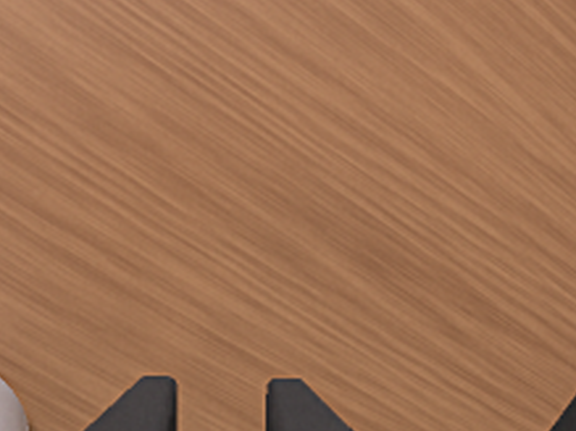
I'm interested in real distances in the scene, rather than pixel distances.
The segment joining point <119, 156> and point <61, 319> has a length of 4.4 centimetres.
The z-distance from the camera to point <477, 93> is 20 centimetres.
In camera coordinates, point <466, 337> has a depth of 21.7 centimetres.
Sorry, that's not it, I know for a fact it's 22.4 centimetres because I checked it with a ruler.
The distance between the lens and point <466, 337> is 22.4 centimetres.
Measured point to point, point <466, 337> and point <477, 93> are 7 centimetres apart.
